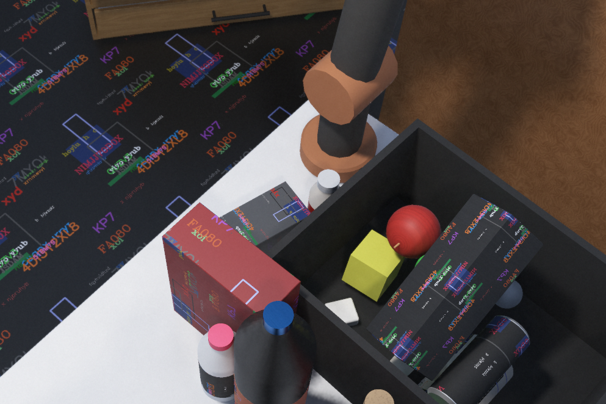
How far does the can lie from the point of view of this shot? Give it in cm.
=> 95.7 centimeters or so.
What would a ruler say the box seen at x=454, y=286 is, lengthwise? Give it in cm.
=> Maybe 20 centimeters.
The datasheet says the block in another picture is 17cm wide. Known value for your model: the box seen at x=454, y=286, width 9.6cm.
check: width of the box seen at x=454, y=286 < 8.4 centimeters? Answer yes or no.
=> No
